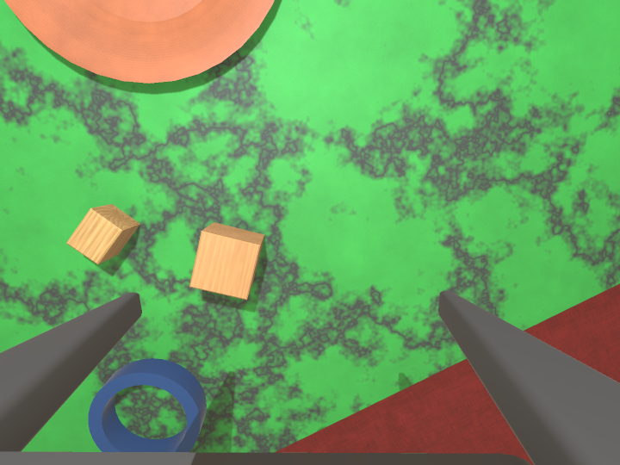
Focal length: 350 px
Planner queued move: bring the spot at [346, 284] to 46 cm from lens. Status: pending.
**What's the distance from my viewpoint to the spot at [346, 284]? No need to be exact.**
The spot at [346, 284] has a depth from the camera of 33 cm.

